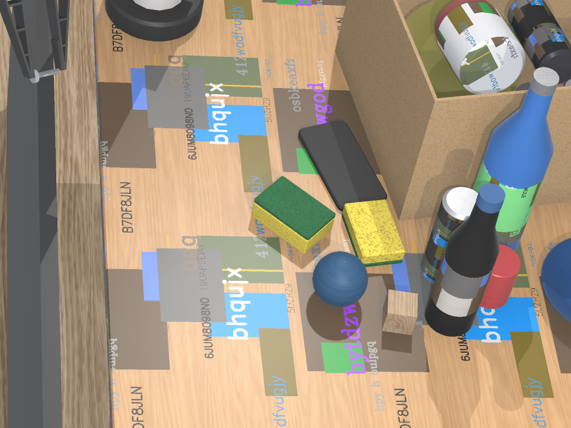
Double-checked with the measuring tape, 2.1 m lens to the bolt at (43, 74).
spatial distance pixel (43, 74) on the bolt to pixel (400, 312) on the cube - 0.5 m
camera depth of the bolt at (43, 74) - 2.1 m
